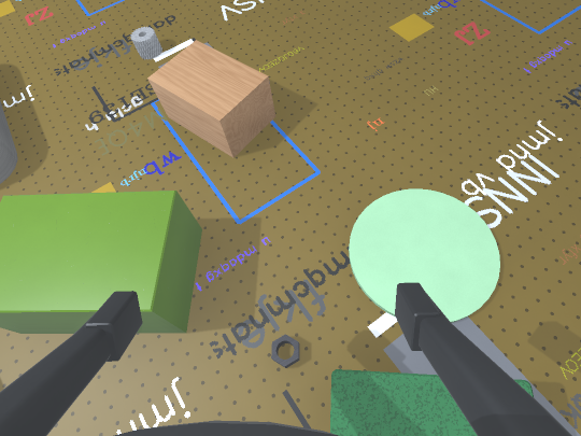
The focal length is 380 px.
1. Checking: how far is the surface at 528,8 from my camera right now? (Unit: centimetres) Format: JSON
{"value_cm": 36.1}
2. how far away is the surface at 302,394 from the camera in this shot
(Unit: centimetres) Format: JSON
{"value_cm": 21.6}
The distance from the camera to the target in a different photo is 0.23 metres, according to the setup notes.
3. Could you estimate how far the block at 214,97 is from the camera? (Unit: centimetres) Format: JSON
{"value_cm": 28.1}
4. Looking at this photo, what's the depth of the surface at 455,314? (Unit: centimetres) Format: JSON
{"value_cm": 22.4}
